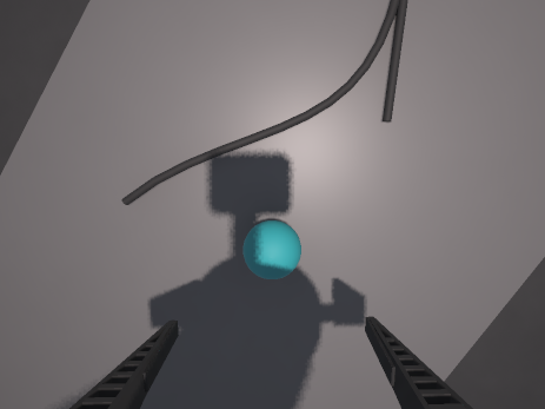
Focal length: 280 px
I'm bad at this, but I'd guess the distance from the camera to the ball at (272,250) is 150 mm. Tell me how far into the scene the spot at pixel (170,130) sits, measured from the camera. 215 mm
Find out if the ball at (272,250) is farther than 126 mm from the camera Yep
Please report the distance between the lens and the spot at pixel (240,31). 201 mm
